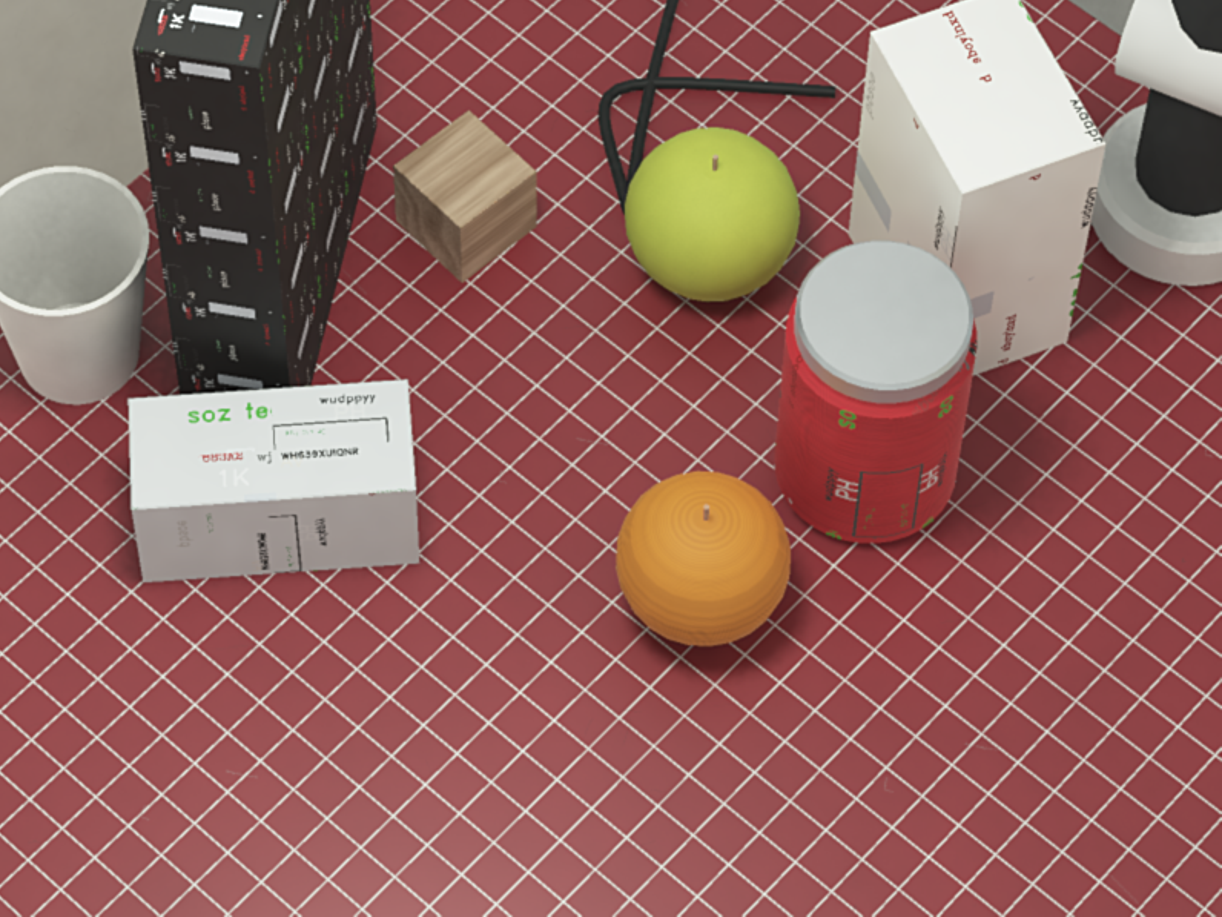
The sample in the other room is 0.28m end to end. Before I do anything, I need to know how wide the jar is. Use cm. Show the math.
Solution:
Distance: about 184.6 cm
Edge pixels: (781, 377), (966, 406)
Size in the image = sqrt((966 - 781)^2 + (406 - 377)^2) = 187 px
Focal length: about 4170 px
Actual size = distance * size in the image / focal length = 184.6 * 187 / 4170 = 8.3 cm
